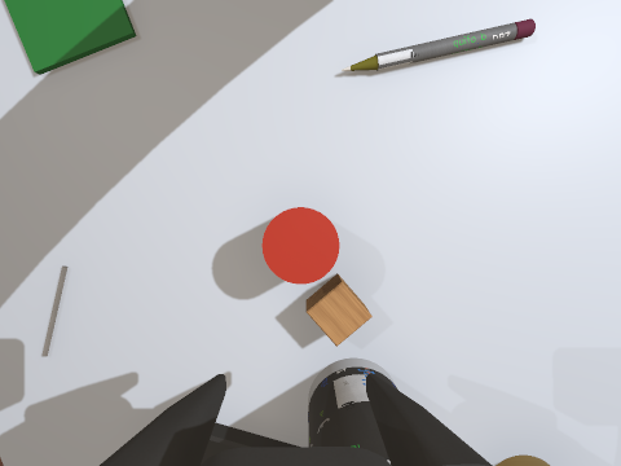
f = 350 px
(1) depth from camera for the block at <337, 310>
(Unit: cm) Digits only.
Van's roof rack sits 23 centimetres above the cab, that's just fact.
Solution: 23.1
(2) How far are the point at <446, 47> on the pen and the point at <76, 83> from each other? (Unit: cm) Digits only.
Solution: 26
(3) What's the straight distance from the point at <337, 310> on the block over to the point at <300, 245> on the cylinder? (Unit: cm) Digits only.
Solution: 5.6
